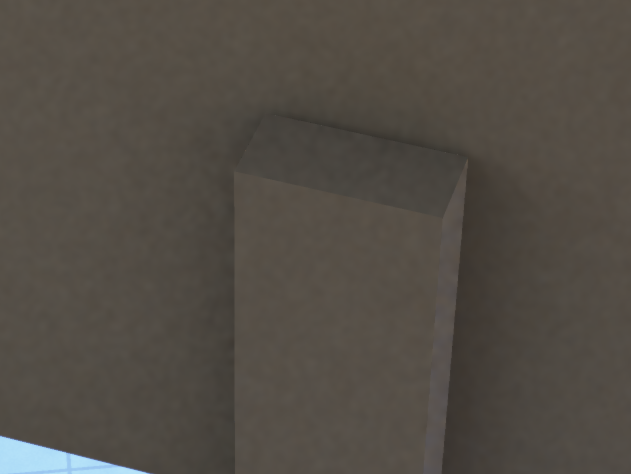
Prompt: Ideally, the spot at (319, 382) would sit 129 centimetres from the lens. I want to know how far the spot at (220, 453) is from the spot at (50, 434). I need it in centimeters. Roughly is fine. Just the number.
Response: 6

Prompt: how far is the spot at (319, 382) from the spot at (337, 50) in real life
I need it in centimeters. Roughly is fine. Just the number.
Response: 10

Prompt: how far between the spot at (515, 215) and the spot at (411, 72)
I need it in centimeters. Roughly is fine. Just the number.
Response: 5

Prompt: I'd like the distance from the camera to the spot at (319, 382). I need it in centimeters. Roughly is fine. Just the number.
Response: 62

